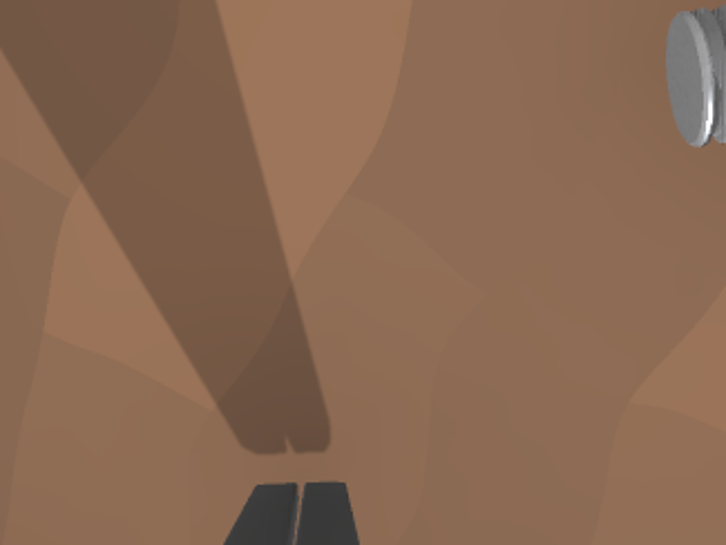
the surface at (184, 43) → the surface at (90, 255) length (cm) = 3.4
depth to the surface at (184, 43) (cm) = 12.9
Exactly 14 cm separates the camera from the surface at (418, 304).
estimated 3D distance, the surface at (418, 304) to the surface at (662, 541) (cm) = 5.5
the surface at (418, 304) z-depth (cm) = 14
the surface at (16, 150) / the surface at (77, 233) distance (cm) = 1.4
